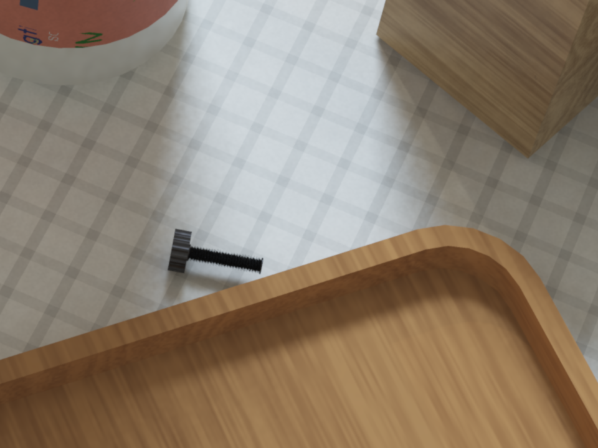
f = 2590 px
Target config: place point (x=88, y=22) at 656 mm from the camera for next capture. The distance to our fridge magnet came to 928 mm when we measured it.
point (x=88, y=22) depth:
590 mm
